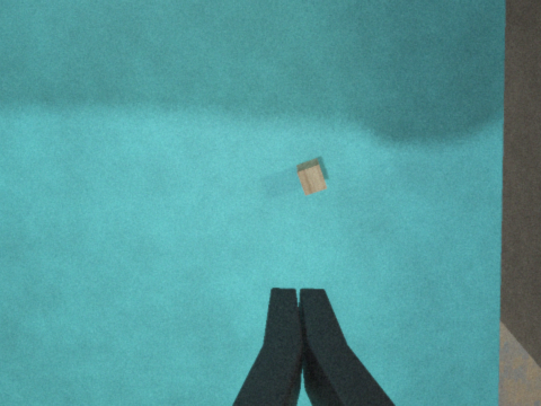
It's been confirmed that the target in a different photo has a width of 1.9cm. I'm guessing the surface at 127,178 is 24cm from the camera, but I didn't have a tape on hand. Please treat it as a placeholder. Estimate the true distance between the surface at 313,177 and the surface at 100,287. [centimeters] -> 28.6
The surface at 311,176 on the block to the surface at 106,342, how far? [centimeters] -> 33.3
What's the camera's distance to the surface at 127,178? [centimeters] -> 43.4
